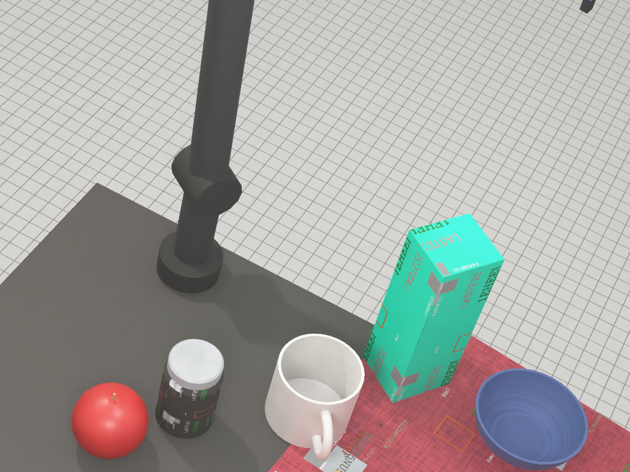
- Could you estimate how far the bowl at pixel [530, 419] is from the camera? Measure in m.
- Around 1.55 meters.
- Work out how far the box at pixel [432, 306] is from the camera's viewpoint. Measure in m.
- Around 1.41 meters.
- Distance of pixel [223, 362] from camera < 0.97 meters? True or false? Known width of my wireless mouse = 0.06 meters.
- False
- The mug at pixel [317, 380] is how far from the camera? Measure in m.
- 1.53 meters.
